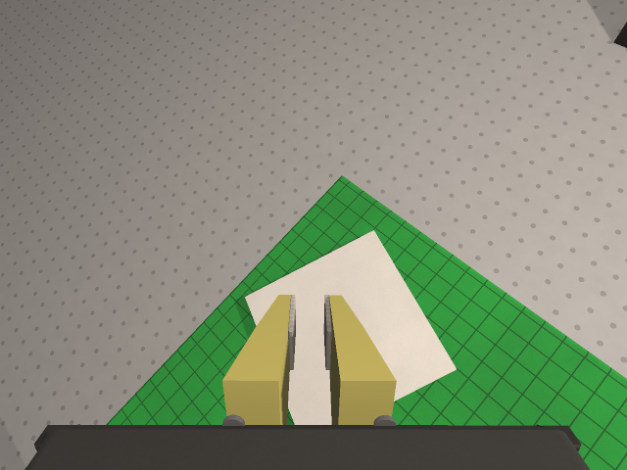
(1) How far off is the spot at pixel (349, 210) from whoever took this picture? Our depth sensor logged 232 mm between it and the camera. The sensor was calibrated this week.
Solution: 232 mm
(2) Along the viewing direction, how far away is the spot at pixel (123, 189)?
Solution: 1294 mm
